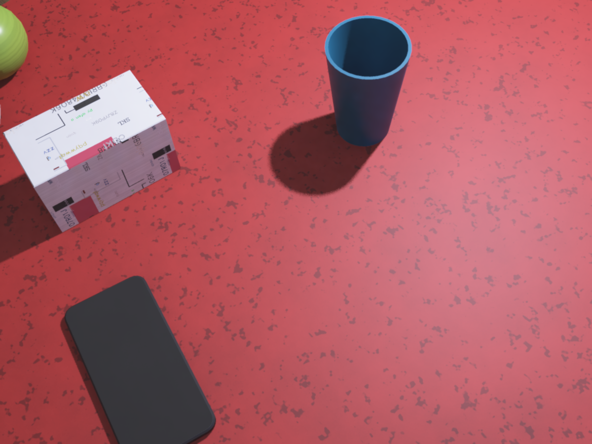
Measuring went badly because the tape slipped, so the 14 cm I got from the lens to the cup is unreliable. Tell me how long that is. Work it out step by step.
Depth: about 67.9 cm
Edges: (342, 138), (377, 16)
Apparent span = sqrt((377 - 342)^2 + (138 - 16)^2) = 127 px
Focal length: about 720 px
True span = depth * apparent span / focal length = 67.9 * 127 / 720 = 12.0 cm
